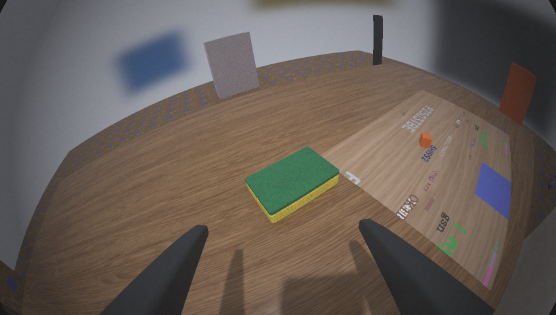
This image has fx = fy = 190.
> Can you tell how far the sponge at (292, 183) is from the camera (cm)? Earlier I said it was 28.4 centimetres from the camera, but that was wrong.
About 22.8 cm from the camera.
